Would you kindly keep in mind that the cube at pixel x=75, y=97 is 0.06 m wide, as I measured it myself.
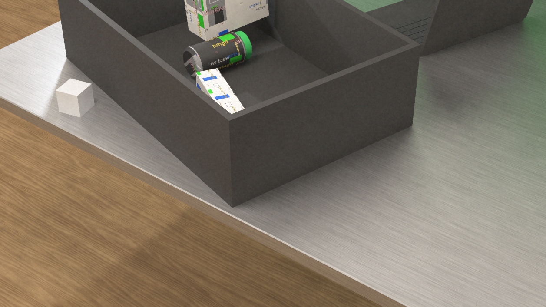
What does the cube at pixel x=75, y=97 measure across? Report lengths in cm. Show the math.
Physical size: about 6.0 cm (given)
Answer: 6.0 cm
